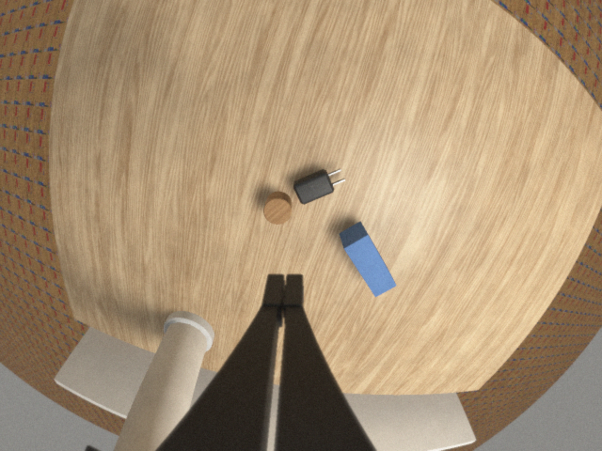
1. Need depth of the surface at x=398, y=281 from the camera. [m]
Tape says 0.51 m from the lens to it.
0.51
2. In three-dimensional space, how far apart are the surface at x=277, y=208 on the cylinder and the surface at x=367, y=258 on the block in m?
0.163
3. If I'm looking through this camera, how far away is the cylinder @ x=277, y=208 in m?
0.405
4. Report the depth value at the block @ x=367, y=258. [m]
0.423
